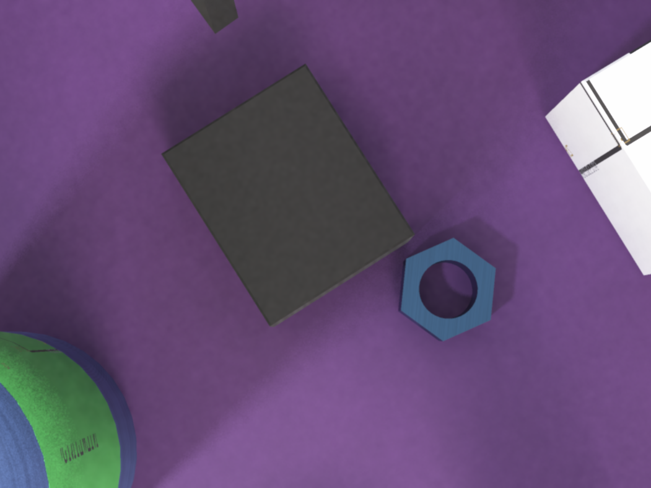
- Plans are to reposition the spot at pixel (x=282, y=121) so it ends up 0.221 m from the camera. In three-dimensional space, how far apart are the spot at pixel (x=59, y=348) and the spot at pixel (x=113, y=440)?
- 0.041 m
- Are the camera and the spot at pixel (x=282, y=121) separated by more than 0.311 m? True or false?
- true
